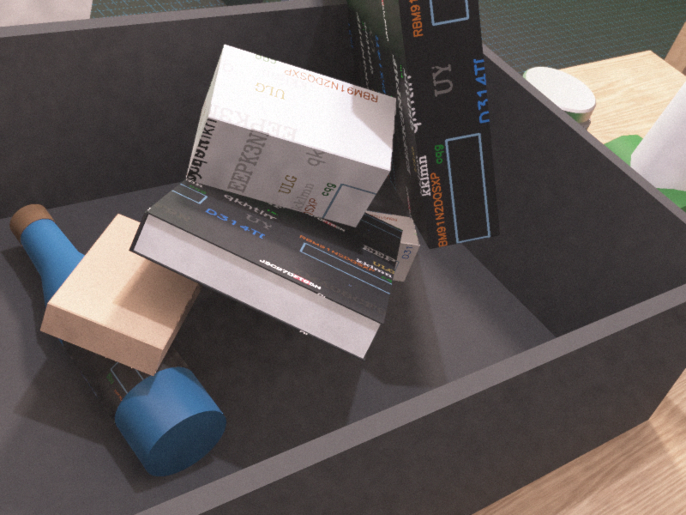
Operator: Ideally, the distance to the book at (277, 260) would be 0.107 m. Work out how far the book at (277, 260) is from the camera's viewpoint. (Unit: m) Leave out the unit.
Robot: 0.668
